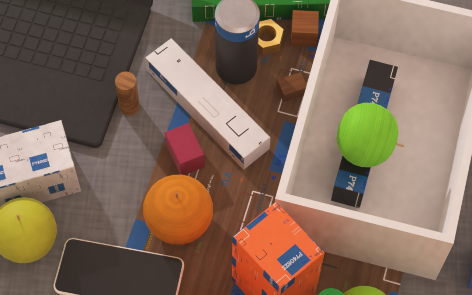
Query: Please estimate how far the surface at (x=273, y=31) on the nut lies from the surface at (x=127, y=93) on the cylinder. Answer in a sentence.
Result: In the real scene, the surface at (x=273, y=31) on the nut and the surface at (x=127, y=93) on the cylinder are separated by 0.7 feet, point to point.
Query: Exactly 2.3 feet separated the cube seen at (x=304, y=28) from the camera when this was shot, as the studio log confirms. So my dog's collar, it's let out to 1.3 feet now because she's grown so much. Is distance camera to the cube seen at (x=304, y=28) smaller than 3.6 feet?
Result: Yes.
